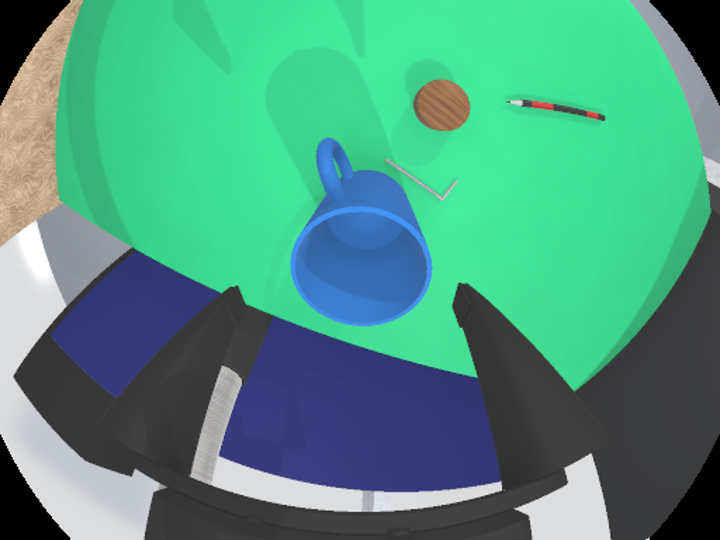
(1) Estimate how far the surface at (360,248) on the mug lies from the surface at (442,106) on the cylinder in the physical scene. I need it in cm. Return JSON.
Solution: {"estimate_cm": 15.6}
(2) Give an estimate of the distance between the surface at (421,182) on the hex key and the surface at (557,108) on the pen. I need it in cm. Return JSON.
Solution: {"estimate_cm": 16.8}
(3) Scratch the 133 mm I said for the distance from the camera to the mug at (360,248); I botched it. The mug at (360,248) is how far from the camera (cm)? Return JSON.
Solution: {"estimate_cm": 25.1}
